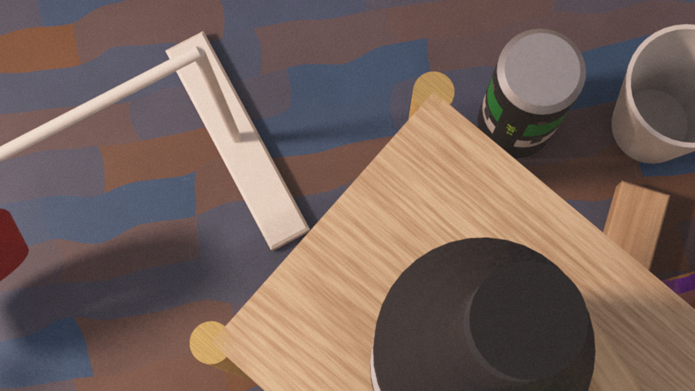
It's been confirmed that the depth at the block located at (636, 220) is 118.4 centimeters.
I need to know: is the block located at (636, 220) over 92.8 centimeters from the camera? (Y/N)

Y

